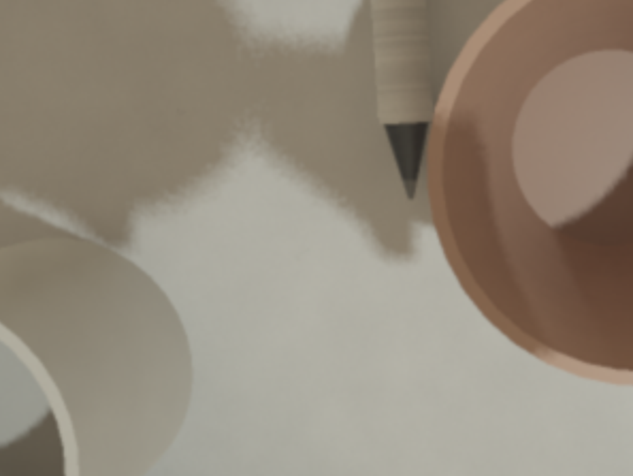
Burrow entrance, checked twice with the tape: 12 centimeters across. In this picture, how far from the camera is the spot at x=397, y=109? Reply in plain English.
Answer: Close to 30.2 centimeters.
